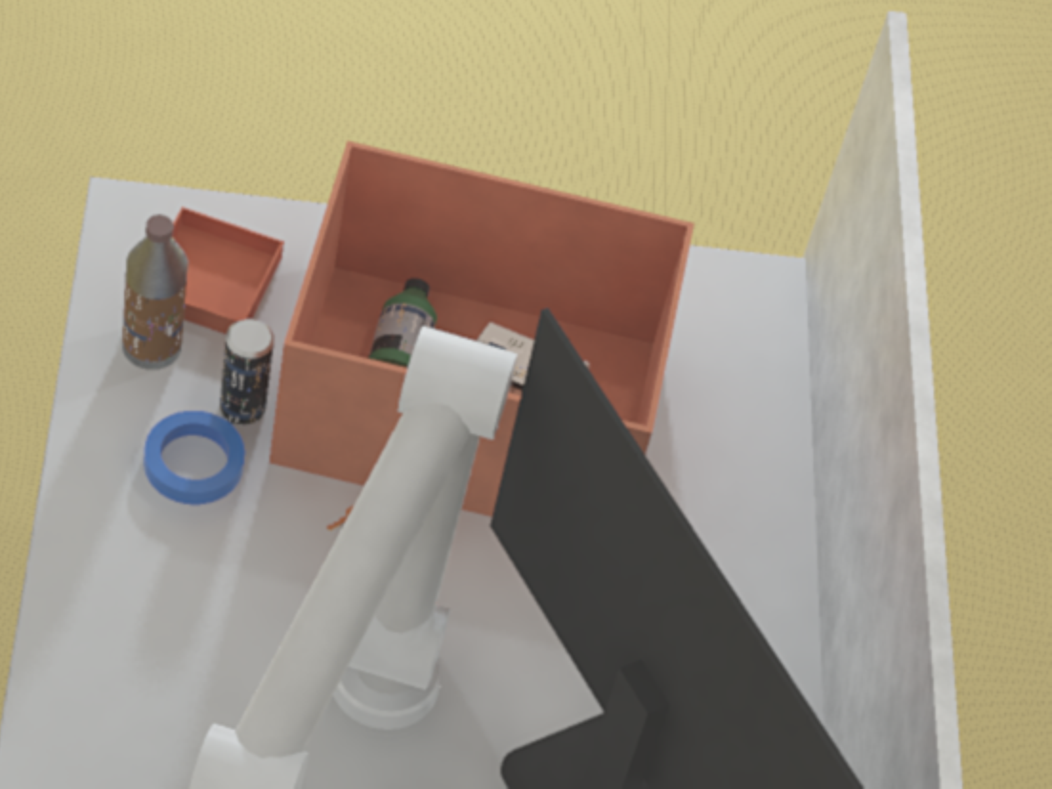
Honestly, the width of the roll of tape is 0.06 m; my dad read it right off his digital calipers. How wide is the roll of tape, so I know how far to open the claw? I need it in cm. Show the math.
Physical size = 6.0 cm (as stated)
There's nothing to calculate: the width is 6.0 cm.
